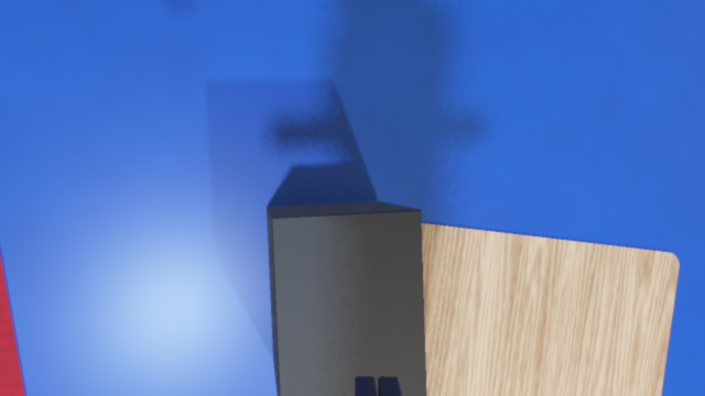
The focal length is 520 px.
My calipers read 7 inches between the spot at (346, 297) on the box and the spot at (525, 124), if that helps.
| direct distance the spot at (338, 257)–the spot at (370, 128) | 4 inches. |
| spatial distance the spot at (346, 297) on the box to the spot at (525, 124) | 7 inches. |
